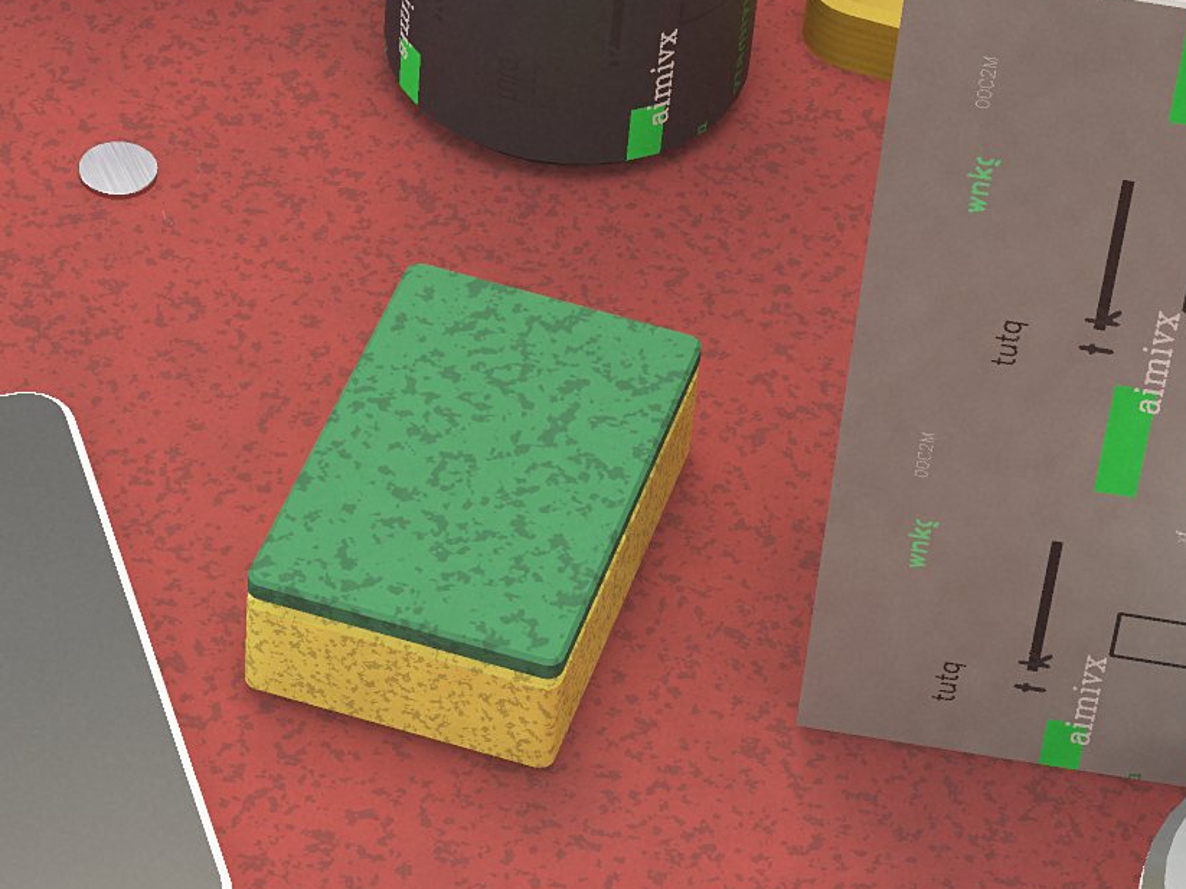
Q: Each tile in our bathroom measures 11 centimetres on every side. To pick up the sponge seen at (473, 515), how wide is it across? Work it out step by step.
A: Depth ~ 99.6 cm
Edge pixels: (315, 443), (631, 581)
Apparent size = sqrt((631 - 315)**2 + (581 - 443)**2) = 345 px
Focal length ~ 4770 px
True size = depth * apparent size / focal length = 99.6 * 345 / 4770 = 7.2 cm
